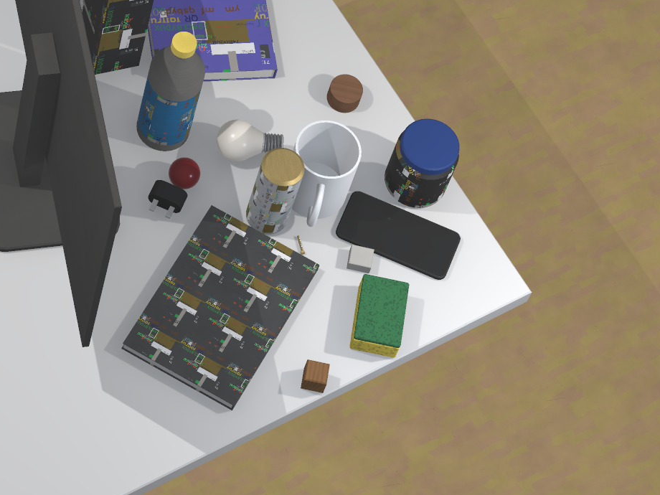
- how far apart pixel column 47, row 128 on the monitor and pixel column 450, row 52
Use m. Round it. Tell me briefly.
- ~1.5 m
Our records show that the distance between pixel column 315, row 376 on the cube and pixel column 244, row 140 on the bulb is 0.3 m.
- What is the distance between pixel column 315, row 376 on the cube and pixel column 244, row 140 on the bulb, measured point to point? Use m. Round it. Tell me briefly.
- Straight line: 0.3 m.
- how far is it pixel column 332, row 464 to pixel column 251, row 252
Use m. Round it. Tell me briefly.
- Straight line: 0.9 m.
